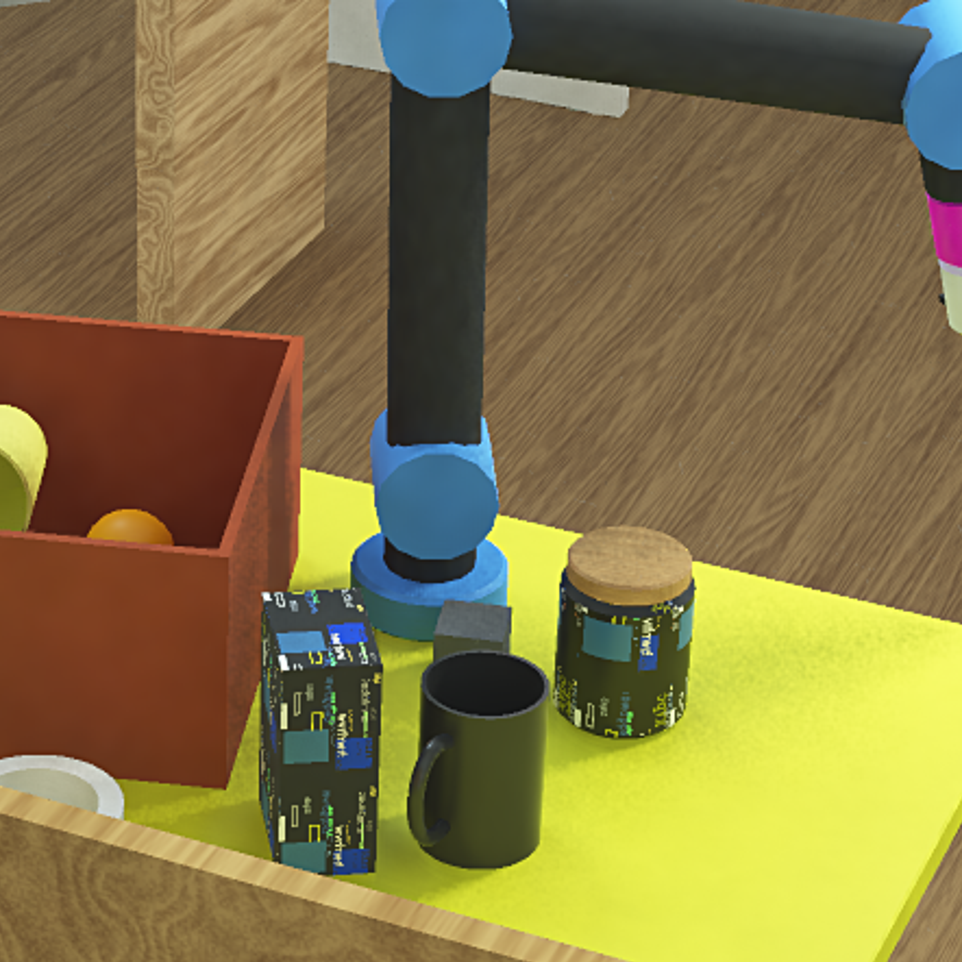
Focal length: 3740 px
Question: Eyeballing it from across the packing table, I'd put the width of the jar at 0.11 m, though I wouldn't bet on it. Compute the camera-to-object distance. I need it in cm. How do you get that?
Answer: Physical size ~ 8.5 cm
Opposite edges: (559, 628), (691, 637)
Apparent size = sqrt((691 - 559)**2 + (637 - 628)**2) = 132 px
Depth = focal length * physical size / apparent size = 3740 * 8.5 / 132 = 240.8 cm
